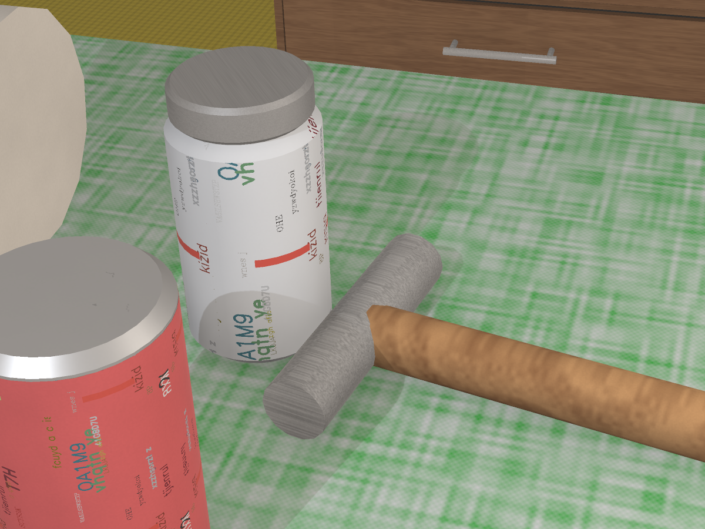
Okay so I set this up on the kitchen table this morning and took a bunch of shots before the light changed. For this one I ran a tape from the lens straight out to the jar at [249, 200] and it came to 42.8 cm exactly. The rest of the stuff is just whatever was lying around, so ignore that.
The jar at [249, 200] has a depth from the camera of 42.8 cm.
